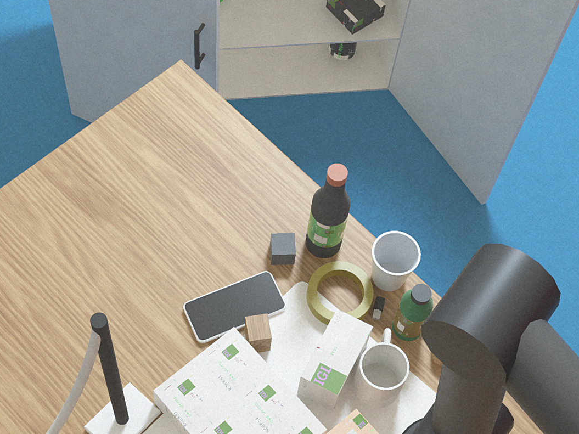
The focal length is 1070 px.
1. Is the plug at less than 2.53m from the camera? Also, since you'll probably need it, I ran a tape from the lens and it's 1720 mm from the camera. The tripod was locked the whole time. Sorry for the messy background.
yes
